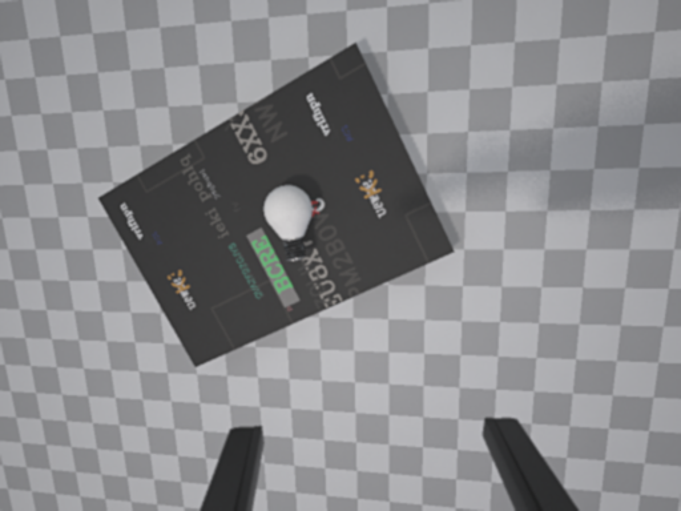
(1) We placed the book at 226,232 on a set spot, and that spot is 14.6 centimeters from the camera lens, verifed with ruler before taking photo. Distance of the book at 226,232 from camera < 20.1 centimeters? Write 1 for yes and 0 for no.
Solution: 1
